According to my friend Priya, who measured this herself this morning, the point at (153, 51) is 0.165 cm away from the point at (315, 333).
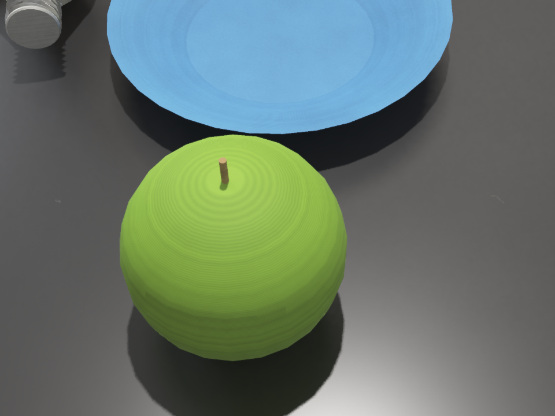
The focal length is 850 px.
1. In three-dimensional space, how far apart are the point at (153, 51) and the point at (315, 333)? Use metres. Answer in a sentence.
About 0.165 meters, going by the photo. Is 0.165 cm a typo?
